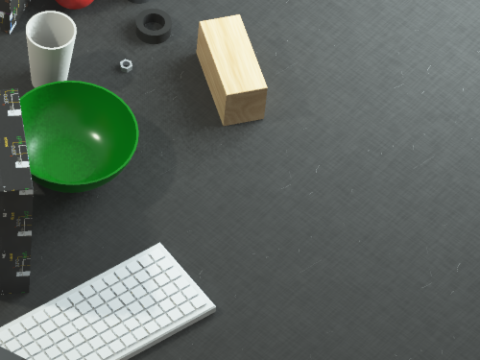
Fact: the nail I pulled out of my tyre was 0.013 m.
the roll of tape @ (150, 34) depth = 5.31 m
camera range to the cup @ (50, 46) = 5.26 m
